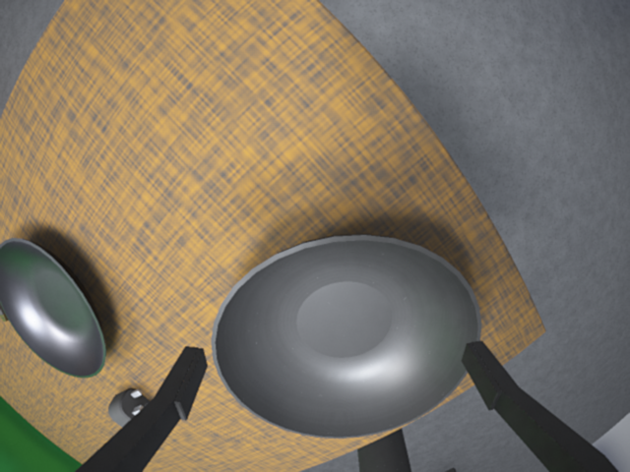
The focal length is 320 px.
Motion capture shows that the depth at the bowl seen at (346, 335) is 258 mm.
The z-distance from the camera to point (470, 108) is 1007 mm.
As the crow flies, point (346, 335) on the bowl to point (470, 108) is 1081 mm.
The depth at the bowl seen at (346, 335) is 258 mm.
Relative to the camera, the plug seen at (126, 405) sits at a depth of 272 mm.
